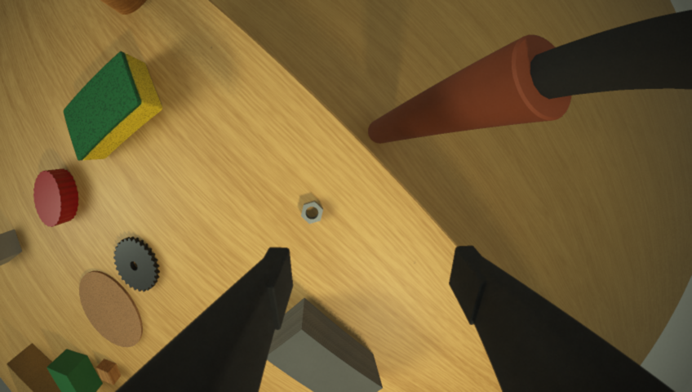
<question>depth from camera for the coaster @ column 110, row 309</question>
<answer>22.4 cm.</answer>
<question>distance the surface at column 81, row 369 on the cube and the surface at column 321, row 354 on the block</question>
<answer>35.9 cm.</answer>
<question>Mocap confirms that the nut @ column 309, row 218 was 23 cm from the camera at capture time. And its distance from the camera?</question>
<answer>23 cm.</answer>
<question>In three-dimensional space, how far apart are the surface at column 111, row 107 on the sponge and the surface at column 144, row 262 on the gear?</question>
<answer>14.7 cm.</answer>
